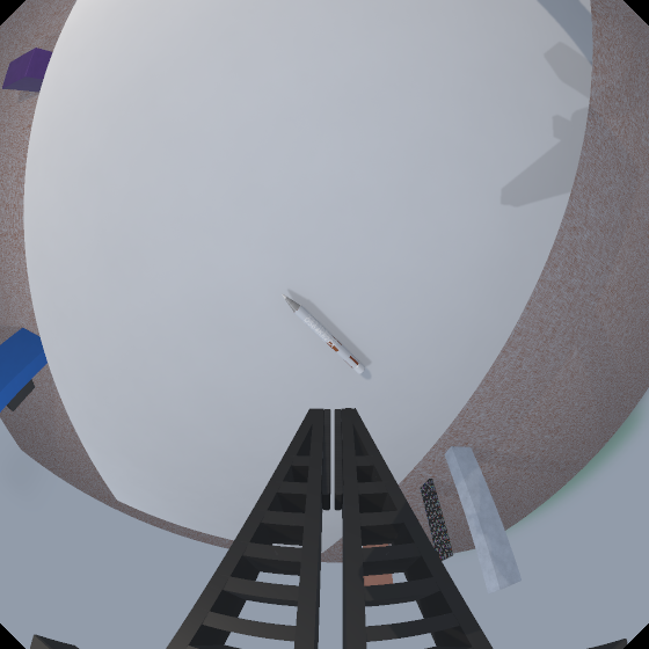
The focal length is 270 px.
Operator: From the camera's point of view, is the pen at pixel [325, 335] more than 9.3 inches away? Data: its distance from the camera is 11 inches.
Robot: yes
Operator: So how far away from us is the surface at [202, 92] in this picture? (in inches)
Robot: 6.7
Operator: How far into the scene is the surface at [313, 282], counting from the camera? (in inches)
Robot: 10.4
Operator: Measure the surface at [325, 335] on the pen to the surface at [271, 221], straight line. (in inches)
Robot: 4.9
